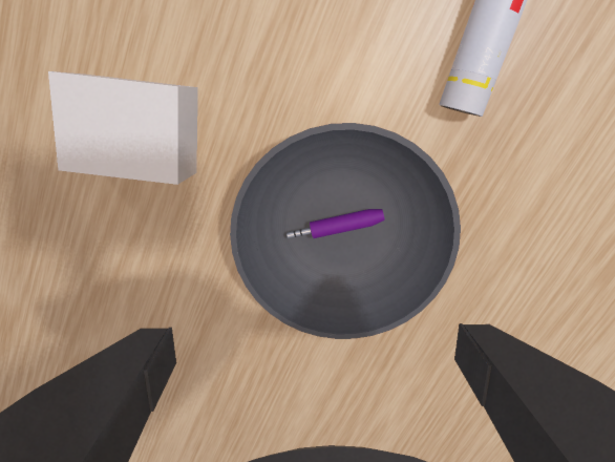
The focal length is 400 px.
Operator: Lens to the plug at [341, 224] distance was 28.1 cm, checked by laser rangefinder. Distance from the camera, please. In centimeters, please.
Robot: I'll go with the given 28.1 cm.
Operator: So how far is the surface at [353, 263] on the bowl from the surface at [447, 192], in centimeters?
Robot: Straight line: 9.1 cm.
